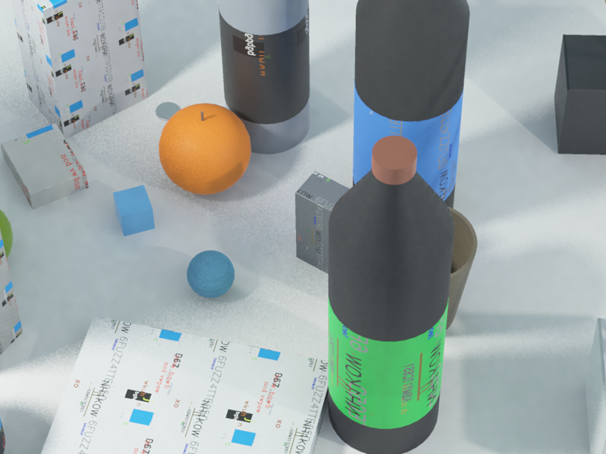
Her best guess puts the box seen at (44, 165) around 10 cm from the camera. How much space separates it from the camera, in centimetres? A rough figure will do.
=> 159 cm
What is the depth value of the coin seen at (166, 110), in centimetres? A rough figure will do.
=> 166 cm
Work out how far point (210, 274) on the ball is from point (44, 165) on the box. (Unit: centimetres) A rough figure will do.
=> 20 cm
